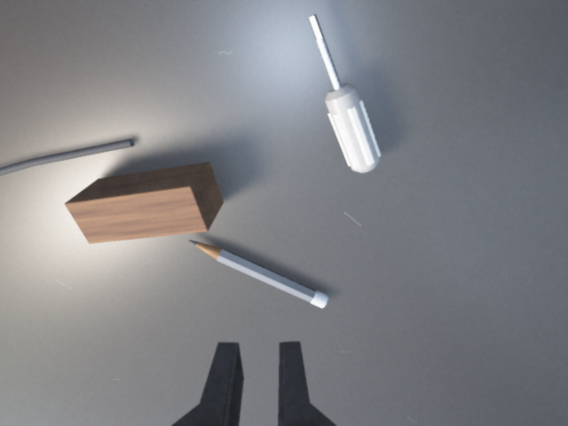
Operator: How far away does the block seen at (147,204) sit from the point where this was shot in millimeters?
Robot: 187
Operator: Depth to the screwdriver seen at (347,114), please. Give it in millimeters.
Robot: 164
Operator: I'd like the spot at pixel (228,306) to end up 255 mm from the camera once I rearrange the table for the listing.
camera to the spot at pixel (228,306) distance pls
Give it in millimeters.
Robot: 274
